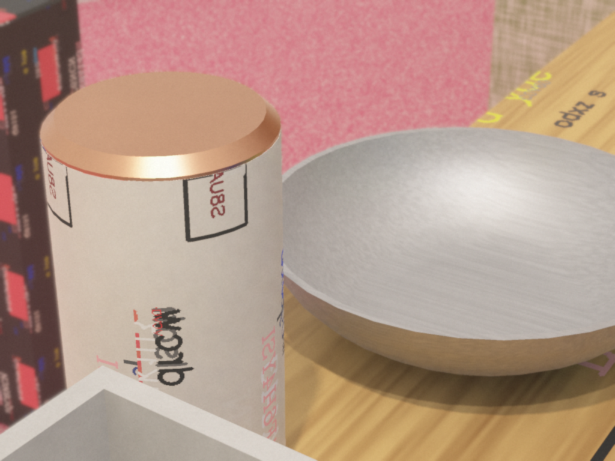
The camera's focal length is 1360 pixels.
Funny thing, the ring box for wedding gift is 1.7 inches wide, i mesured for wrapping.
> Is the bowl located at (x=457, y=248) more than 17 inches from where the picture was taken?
Yep
